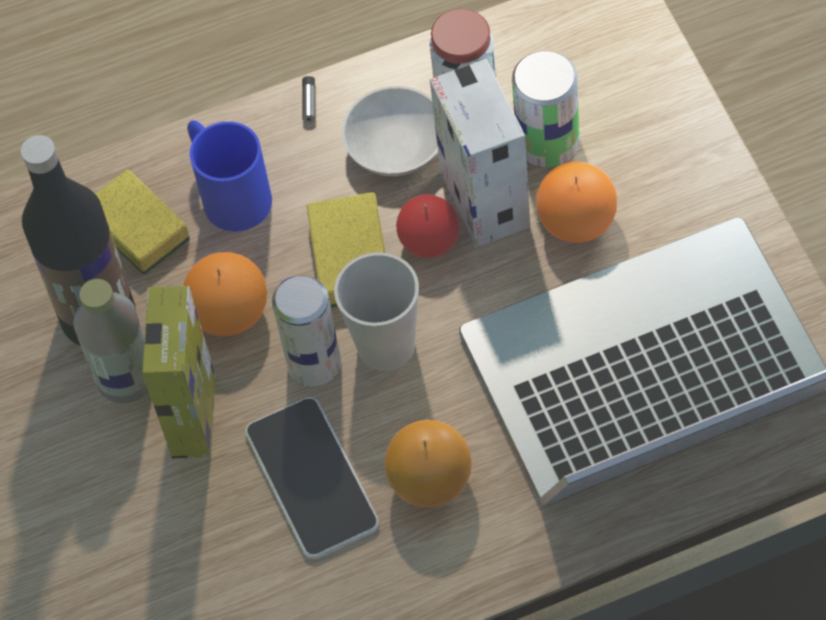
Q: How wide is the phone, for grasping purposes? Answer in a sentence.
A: Width-wise, the phone comes in at 8 cm.
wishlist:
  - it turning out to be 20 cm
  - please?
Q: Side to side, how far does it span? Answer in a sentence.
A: The width of the phone is 8 cm.
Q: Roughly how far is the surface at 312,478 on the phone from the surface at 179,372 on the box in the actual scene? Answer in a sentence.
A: Measured point to point, the surface at 312,478 on the phone and the surface at 179,372 on the box are 20 cm apart.
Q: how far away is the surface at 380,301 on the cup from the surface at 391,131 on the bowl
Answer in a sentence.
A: Going straight from the surface at 391,131 on the bowl to the surface at 380,301 on the cup covers 23 cm.
